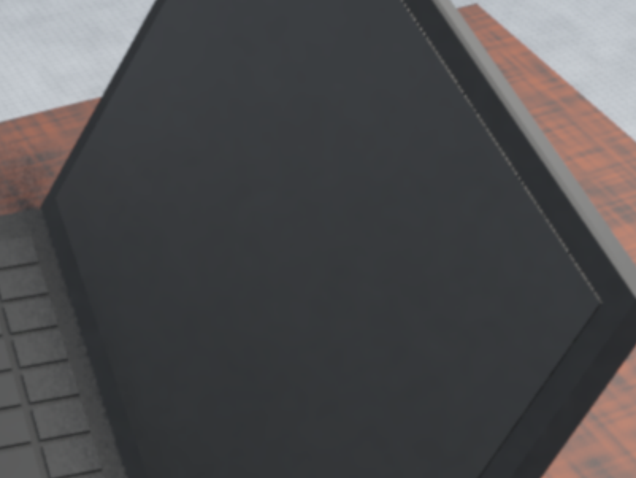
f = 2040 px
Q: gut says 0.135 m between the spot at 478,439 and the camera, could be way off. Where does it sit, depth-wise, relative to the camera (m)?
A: 0.491
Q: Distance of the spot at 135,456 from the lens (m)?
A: 0.642
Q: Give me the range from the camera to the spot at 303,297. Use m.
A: 0.58
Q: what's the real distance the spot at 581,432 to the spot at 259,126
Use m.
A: 0.152
